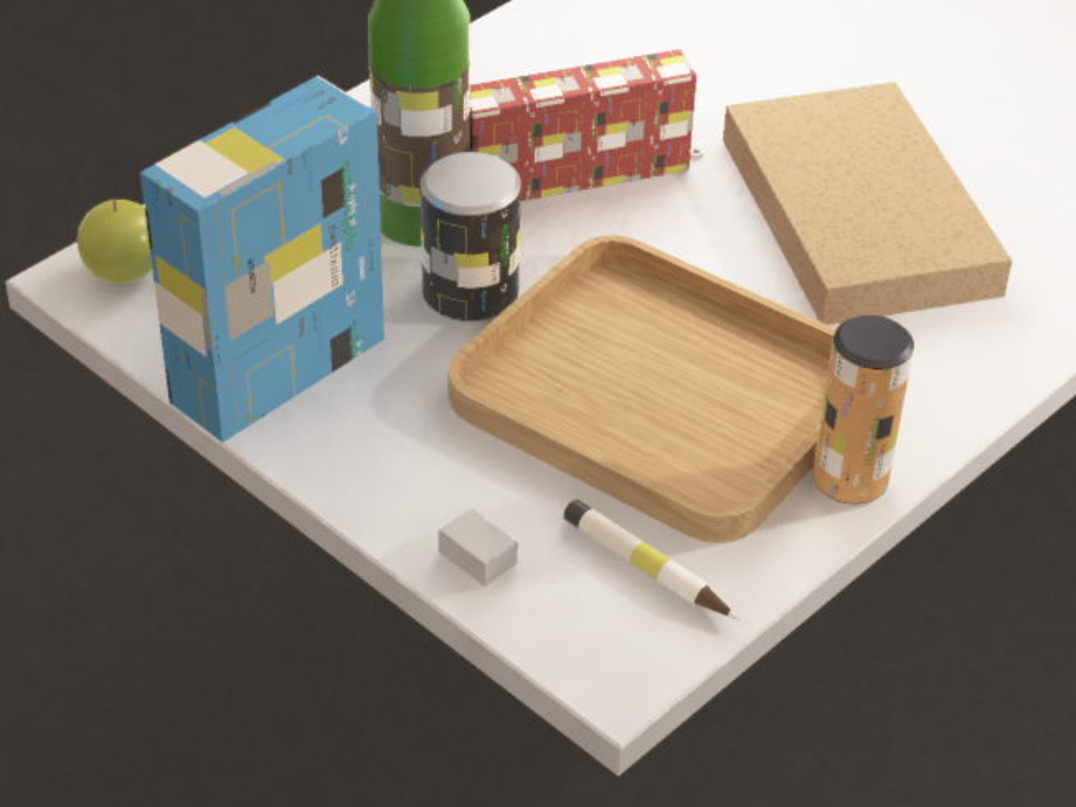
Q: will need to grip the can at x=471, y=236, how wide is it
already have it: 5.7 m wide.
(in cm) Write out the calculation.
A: 5.7 m can't be right, so I'll go by the picture.
Depth ≈ 162.5 cm
Edges: (421, 236), (519, 236)
Size in the image = 519 - 421 = 98 px
Focal length ≈ 2210 px
True size = depth * size in the image / focal length = 162.5 * 98 / 2210 = 7.2 cm
